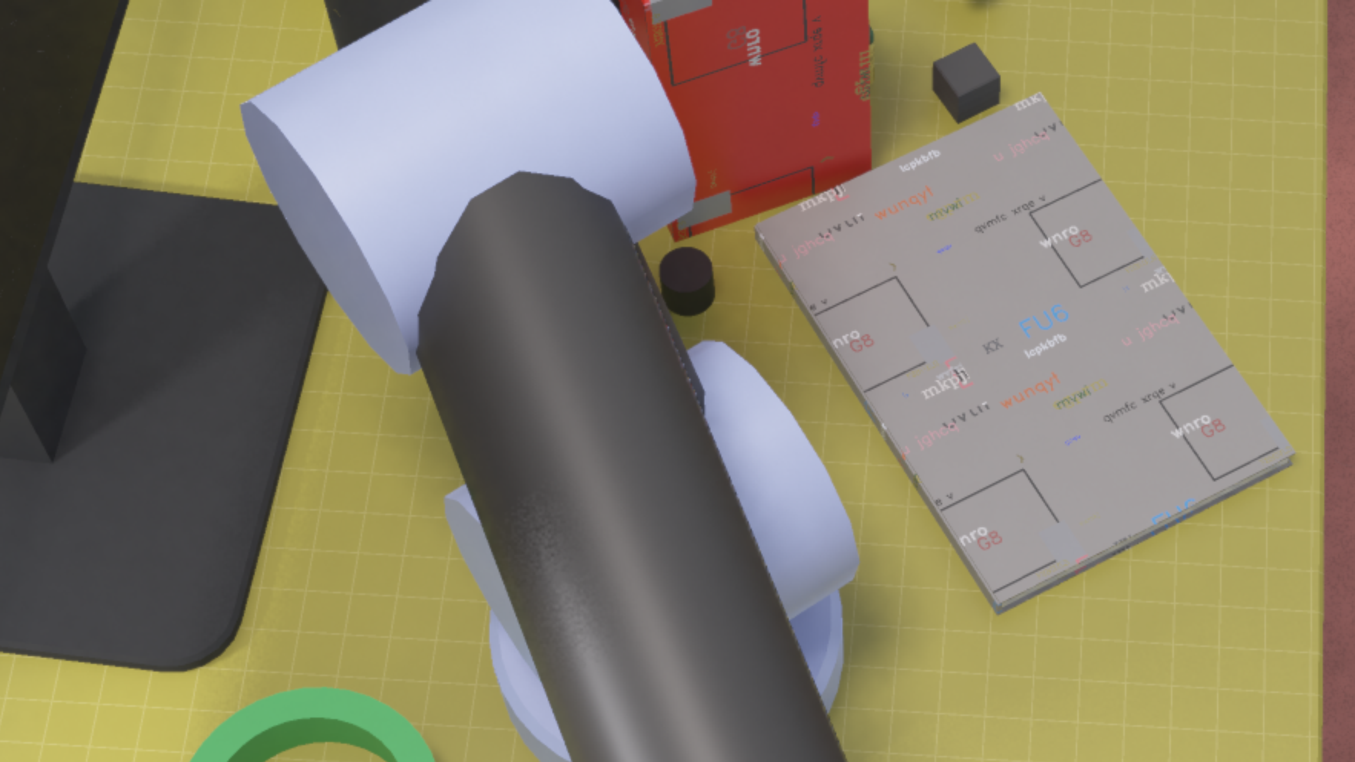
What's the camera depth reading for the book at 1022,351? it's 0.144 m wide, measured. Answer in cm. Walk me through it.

True span: about 14.4 cm (your figure)
Edges: (883, 435), (1158, 259)
Span in pixels = sqrt((1158 - 883)^2 + (435 - 259)^2) = 326 px
Focal length: about 2950 px
Distance from the camera = focal length * true span / span in pixels = 2950 * 14.4 / 326 = 130.3 cm
